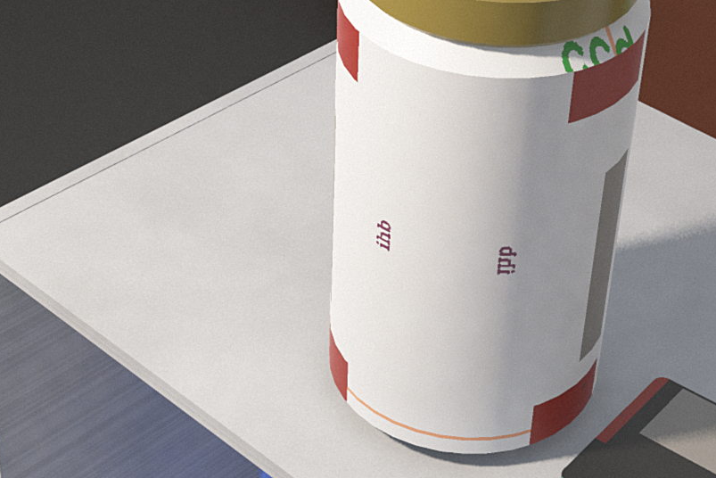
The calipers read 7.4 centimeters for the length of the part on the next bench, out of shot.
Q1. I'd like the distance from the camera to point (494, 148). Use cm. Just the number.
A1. 40.5

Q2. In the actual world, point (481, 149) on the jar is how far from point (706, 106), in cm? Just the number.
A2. 240

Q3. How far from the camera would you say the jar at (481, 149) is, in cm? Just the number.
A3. 40.6

